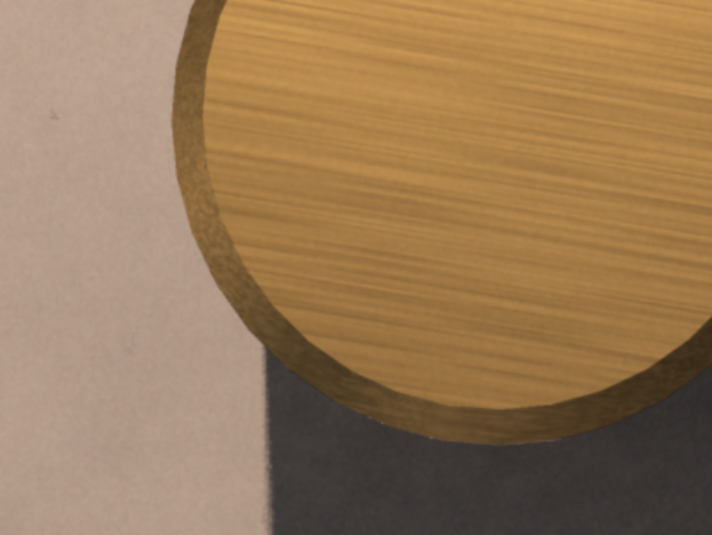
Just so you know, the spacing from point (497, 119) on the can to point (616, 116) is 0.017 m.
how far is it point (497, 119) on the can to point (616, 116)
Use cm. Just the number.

1.7

